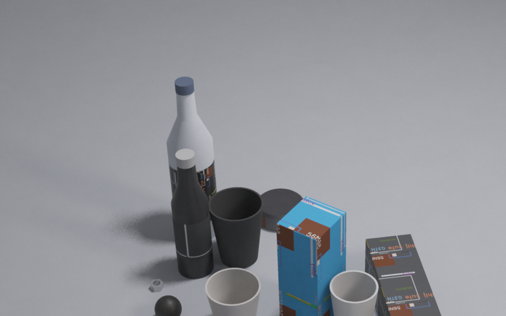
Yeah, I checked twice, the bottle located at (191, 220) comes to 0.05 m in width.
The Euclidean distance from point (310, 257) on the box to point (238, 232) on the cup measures 0.17 m.
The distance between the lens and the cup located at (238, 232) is 1.47 m.
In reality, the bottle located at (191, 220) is 0.05 m wide.
